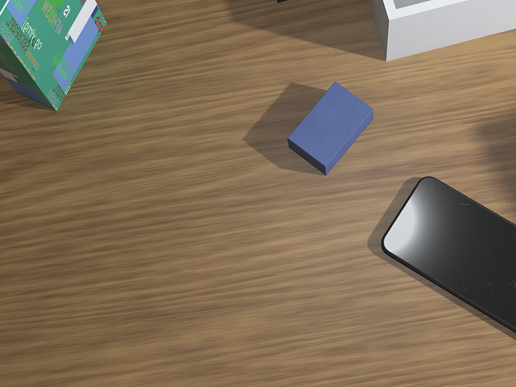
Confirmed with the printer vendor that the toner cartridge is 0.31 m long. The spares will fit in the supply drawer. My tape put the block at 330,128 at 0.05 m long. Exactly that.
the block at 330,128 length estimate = 0.05 m
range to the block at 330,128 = 0.67 m
